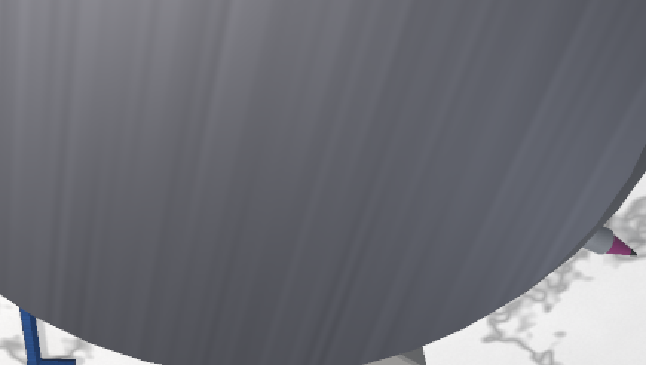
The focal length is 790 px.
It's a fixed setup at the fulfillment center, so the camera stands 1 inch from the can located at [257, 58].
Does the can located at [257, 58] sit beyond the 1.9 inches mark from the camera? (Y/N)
N
